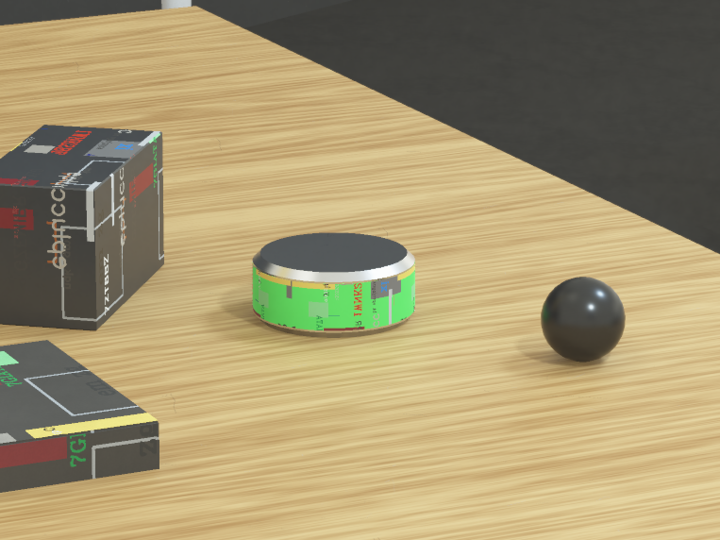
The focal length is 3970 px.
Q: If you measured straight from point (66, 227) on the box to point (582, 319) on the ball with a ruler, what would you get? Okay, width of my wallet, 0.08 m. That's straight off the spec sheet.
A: The 3D distance between point (66, 227) on the box and point (582, 319) on the ball comes to 0.27 m.
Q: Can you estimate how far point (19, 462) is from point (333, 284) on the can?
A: As the crow flies, point (333, 284) on the can to point (19, 462) is 0.27 m.
